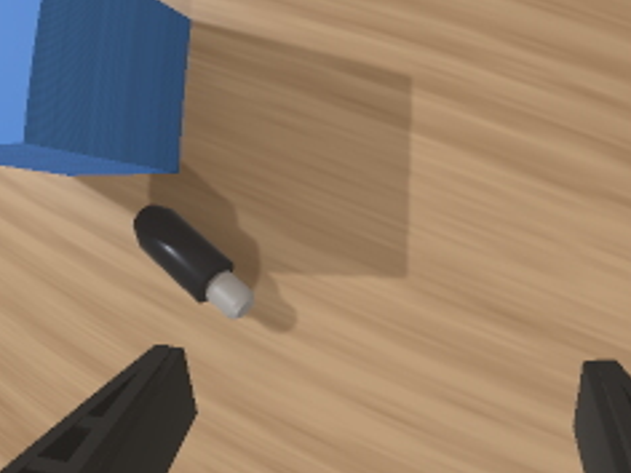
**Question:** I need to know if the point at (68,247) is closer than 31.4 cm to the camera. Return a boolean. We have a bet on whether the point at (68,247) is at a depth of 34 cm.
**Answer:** True

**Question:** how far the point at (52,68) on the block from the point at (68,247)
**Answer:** 10.1 cm

